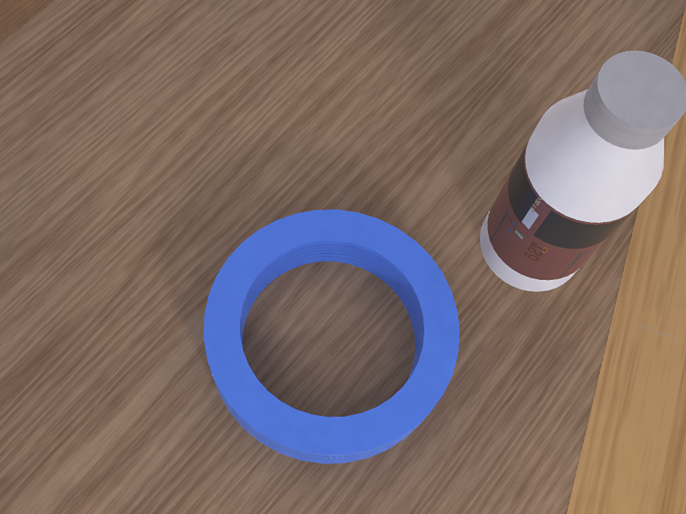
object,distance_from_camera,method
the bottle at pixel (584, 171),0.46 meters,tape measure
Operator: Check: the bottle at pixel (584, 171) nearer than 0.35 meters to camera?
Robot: no
